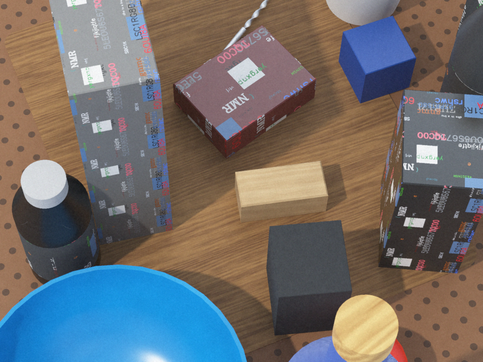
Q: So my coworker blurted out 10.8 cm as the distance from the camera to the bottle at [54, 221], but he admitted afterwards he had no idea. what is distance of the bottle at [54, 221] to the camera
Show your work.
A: Real size ≈ 5.2 cm
Edges: (17, 230), (90, 205)
Size in pixels = sqrt((90 - 17)^2 + (230 - 205)^2) = 77 px
Focal length ≈ 1210 px
Depth = focal length * real size / size in pixels = 1210 * 5.2 / 77 = 81.7 cm
